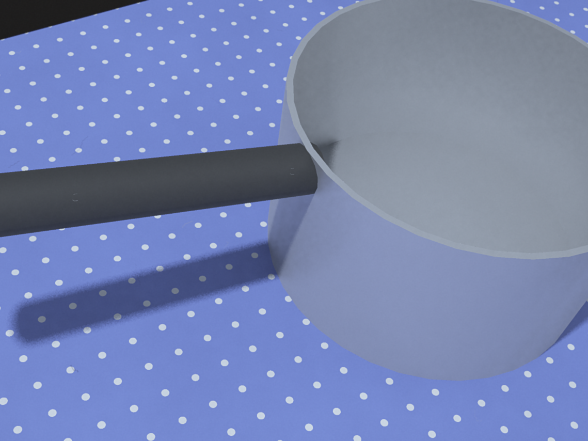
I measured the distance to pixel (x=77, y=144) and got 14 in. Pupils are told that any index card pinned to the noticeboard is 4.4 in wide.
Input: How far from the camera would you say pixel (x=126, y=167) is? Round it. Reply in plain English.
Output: That's 9 in.
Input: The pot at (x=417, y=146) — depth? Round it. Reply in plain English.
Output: The camera is 15 in from the pot at (x=417, y=146).
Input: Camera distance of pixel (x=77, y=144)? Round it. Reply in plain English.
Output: That's given as 14 in.
